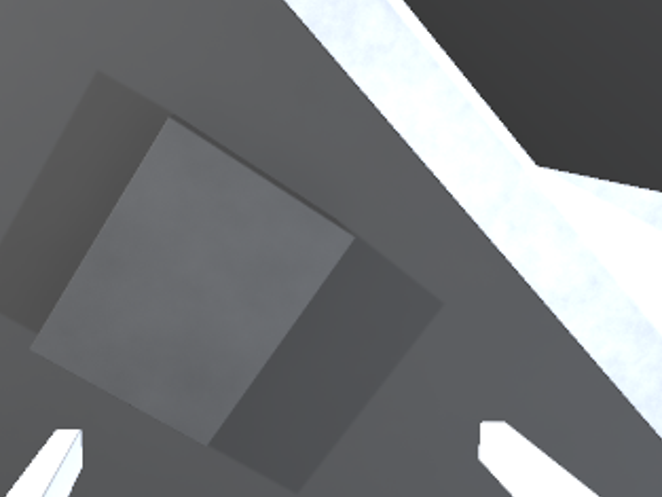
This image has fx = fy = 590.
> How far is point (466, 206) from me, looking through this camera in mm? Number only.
1351
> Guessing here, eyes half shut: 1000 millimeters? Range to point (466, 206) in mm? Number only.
1351
